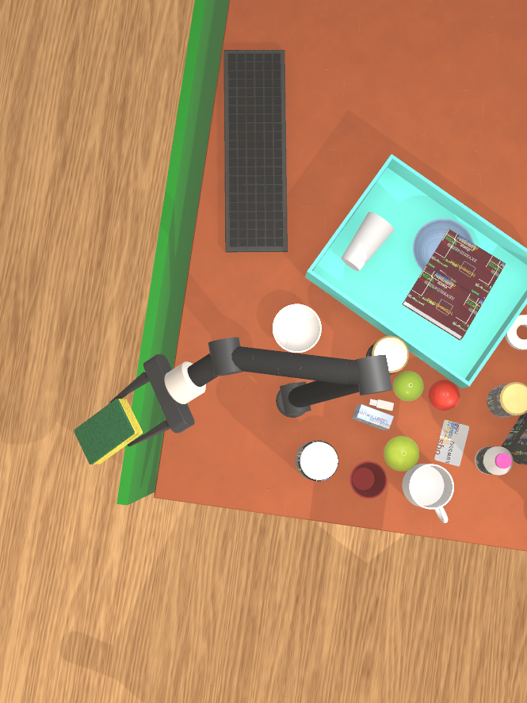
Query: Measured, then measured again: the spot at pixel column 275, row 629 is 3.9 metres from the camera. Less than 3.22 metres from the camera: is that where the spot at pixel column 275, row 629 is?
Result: no
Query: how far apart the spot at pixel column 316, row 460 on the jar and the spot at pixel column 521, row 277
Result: 0.77 metres
